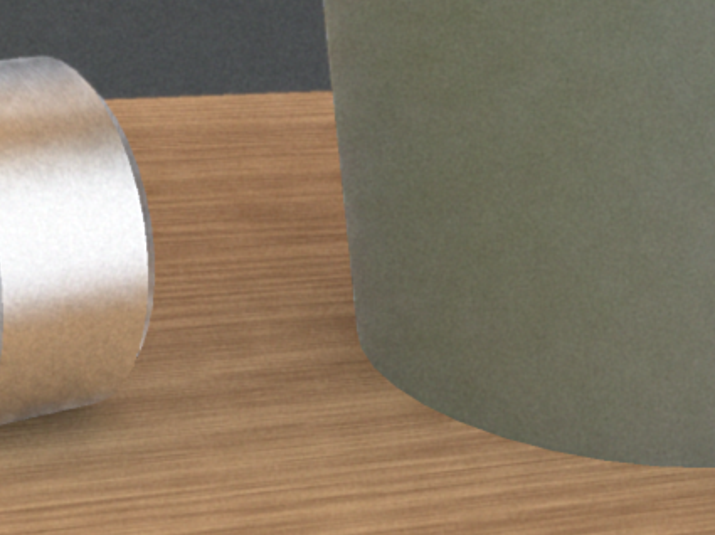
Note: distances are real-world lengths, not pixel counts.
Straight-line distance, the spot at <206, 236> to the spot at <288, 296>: 1 inch.
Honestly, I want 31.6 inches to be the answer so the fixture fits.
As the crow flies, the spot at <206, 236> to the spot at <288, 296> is 1 inch.
